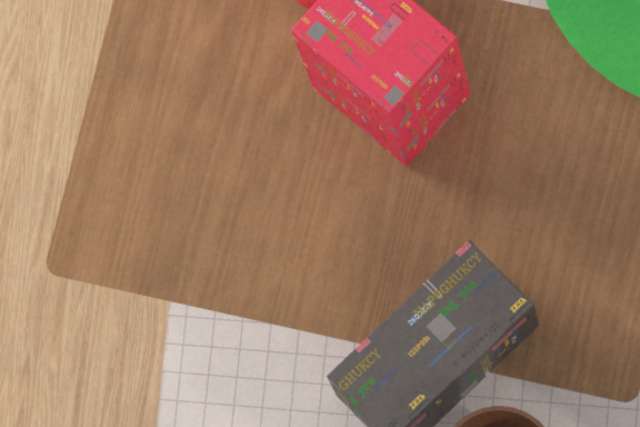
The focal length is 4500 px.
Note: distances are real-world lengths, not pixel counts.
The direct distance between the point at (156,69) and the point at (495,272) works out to 0.3 meters.
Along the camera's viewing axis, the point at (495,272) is 2.99 meters out.
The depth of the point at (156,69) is 3.12 meters.
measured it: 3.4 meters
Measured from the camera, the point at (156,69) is 3.4 meters away.
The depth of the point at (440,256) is 3.35 meters.
